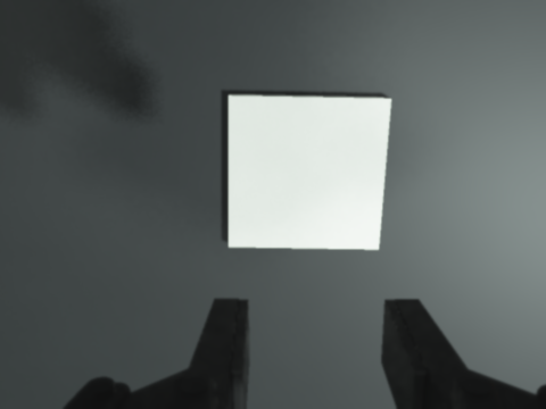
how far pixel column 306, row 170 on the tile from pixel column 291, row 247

approx 3.2cm

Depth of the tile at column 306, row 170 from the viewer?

Approximately 23.2cm.

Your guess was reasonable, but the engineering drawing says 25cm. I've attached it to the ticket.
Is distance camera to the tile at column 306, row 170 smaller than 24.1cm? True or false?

False

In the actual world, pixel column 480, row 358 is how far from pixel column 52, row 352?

Straight line: 20cm.

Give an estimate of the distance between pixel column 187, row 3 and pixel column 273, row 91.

I get 4.8cm.

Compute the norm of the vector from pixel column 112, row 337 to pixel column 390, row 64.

It comes to 17.3cm.

